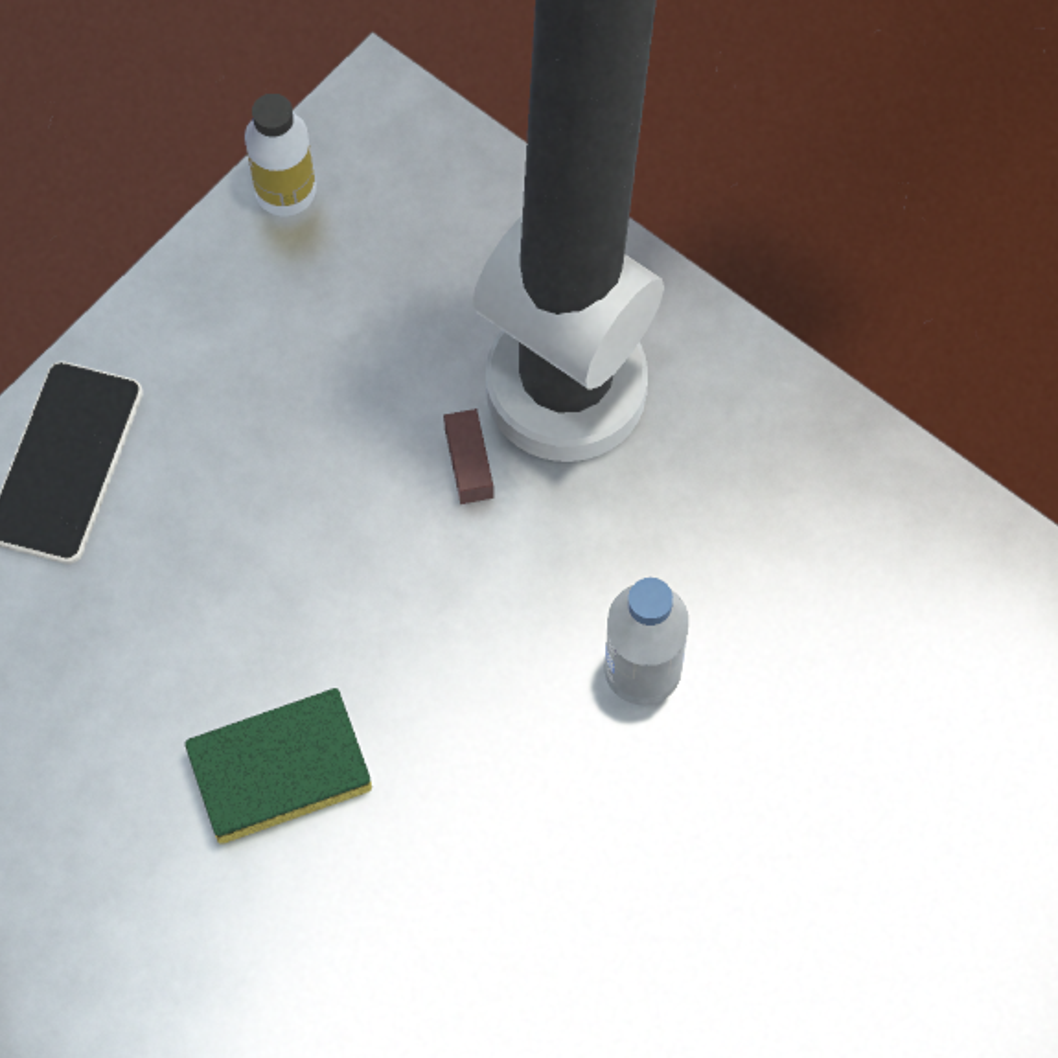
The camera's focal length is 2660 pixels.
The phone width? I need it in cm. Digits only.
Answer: 7
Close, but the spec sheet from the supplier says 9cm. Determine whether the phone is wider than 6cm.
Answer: Yes
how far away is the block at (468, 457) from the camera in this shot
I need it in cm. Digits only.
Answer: 237
